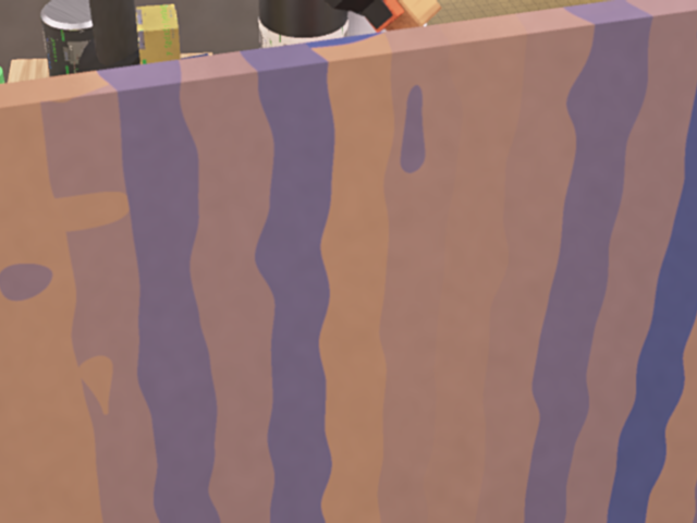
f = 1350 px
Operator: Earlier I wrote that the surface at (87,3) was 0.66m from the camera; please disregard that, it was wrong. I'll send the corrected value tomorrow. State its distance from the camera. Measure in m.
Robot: 1.436m
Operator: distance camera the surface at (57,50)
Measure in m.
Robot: 1.422m
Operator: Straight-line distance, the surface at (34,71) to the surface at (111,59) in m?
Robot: 0.264m
